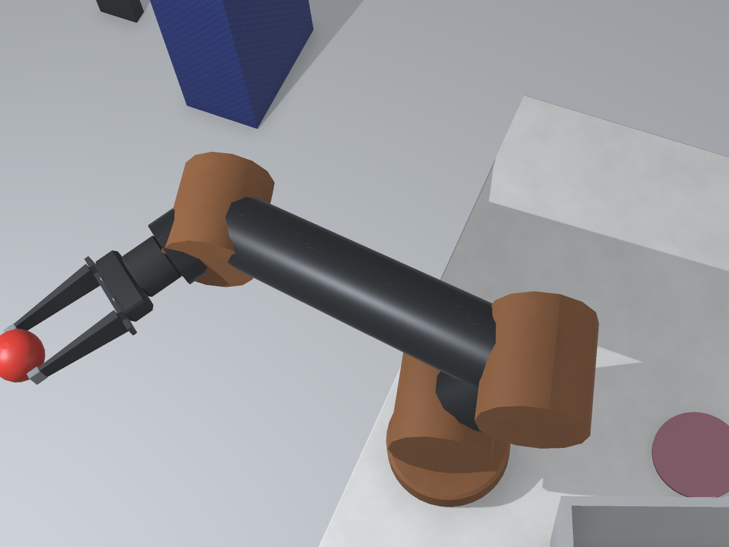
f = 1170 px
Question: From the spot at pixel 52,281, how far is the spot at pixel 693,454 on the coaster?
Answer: 5 feet.

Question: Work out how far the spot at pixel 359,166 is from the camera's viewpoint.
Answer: 8 feet.

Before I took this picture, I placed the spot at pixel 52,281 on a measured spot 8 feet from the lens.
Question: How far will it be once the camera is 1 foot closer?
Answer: 7 feet.

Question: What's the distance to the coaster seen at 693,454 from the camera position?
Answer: 5 feet.

